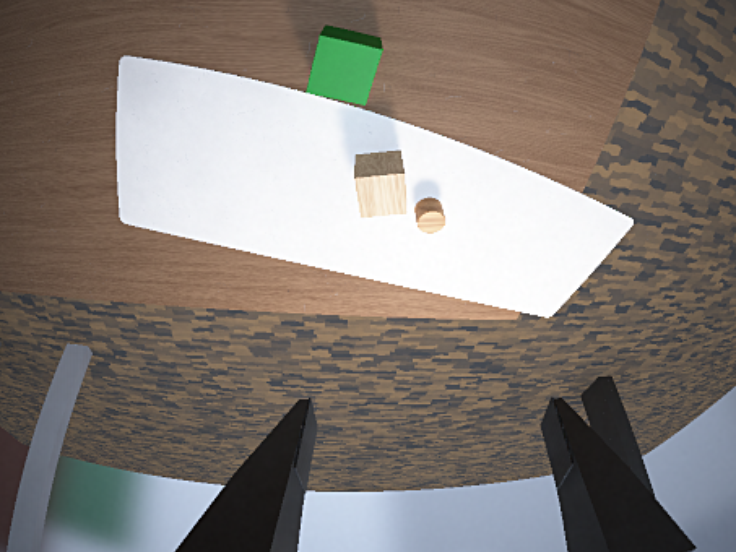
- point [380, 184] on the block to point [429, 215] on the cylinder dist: 8 centimetres
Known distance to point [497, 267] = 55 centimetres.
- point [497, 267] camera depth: 55 centimetres
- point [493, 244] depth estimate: 52 centimetres
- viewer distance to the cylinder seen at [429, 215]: 45 centimetres
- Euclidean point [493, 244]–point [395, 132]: 21 centimetres
